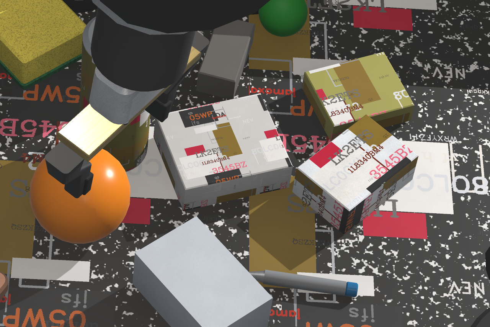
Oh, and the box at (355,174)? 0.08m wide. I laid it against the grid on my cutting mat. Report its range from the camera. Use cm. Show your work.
True size = 8.0 cm (your figure)
Edge pixels: (312, 208), (397, 139)
Size in pixels = sqrt((397 - 312)^2 + (208 - 139)^2) = 109 px
Focal length: about 1960 px
Distance = focal length * true size / size in pixels = 1960 * 8.0 / 109 = 143.9 cm
